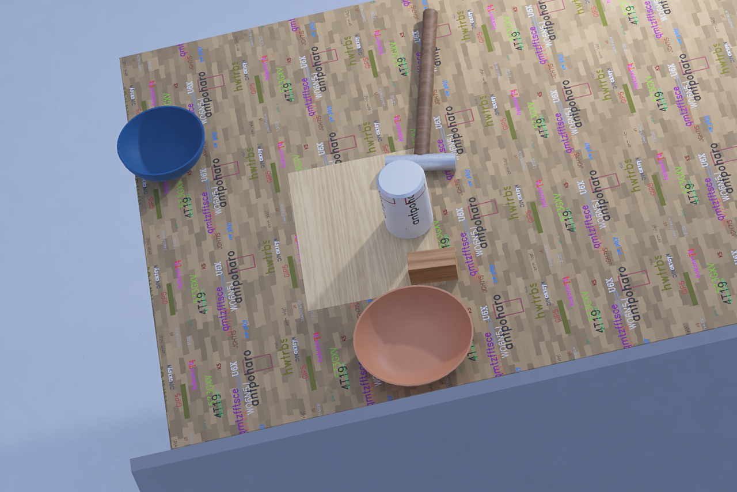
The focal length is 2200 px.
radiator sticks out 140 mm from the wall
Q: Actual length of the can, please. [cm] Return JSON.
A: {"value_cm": 12}
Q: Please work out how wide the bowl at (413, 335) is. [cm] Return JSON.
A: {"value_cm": 18}
